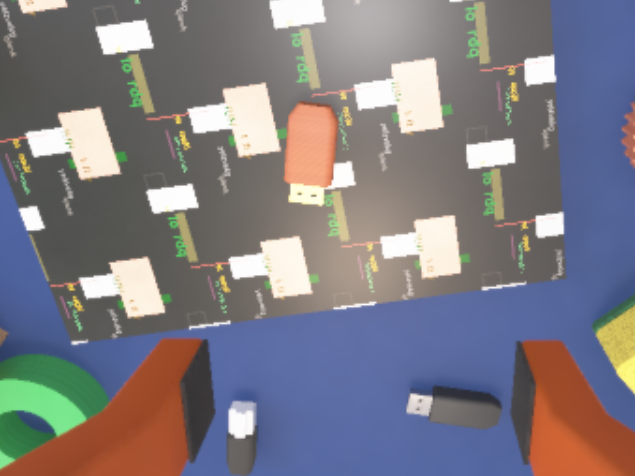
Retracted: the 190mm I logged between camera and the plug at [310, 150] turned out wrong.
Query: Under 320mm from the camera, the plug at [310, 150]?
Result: Yes.
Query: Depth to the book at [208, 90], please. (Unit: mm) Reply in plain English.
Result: Depth: 237mm.
